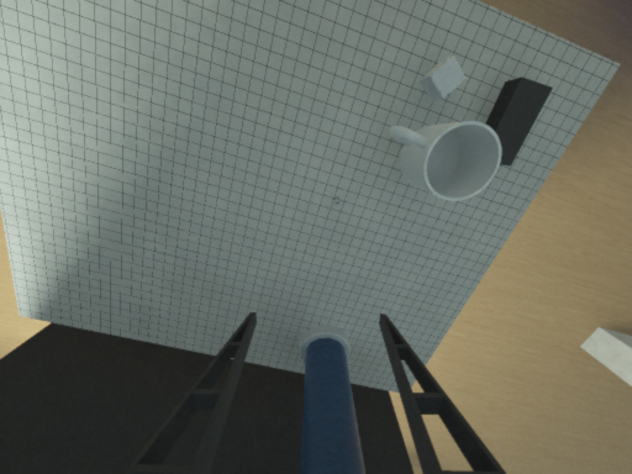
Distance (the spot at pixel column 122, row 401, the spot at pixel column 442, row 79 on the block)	65.7 centimetres
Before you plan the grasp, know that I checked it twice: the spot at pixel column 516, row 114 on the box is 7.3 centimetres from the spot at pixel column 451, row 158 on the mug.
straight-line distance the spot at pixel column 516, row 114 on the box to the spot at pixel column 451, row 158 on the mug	7.3 centimetres
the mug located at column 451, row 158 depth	30.5 centimetres
